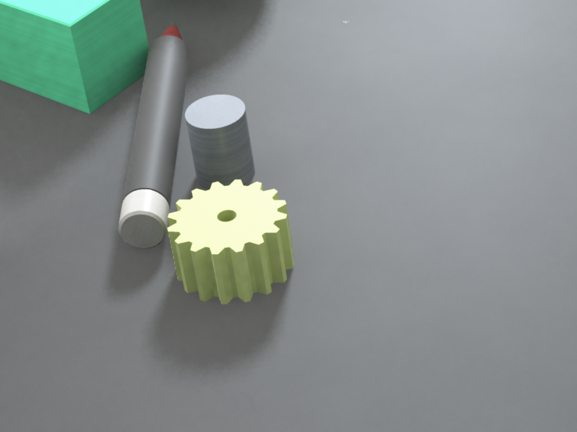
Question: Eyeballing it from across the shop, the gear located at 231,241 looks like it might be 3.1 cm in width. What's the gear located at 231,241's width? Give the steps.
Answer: Distance from the camera ≈ 54.2 cm
Endpoints: (172, 250), (290, 233)
Size in the image = √((290 − 172)² + (250 − 233)²) = 119 px
Focal length ≈ 1560 px
Physical size = distance from the camera × size in the image / focal length = 54.2 × 119 / 1560 = 4.1 cm
